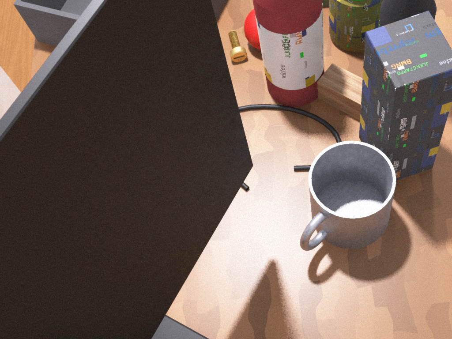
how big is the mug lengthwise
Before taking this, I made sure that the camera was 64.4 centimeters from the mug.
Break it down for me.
Depth = 64.4 cm (your figure)
Opposite edges: (343, 247), (357, 141)
Size in pixels = √((357 - 343)² + (247 - 141)²) = 107 px
Focal length ≈ 640 px
True size = depth · size in pixels / focal length = 64.4 · 107 / 640 = 10.8 cm
